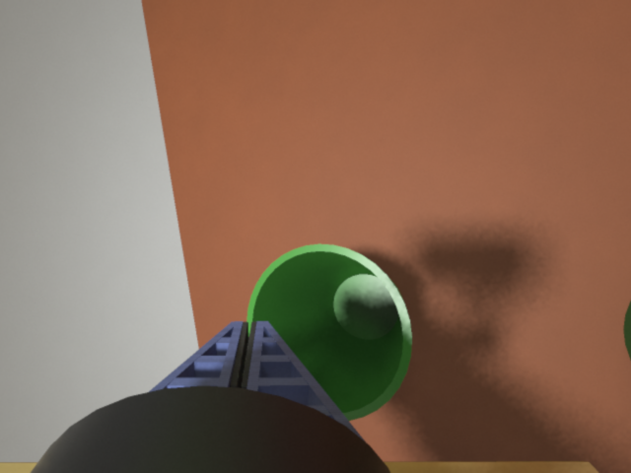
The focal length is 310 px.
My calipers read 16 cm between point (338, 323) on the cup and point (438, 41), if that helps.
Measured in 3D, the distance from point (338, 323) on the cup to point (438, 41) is 16 cm.
